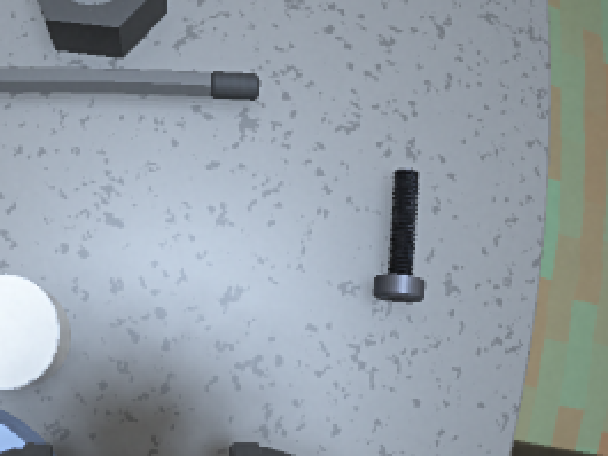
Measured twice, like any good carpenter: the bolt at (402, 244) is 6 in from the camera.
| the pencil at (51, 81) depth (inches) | 5.7 |
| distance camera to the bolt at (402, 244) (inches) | 6 |
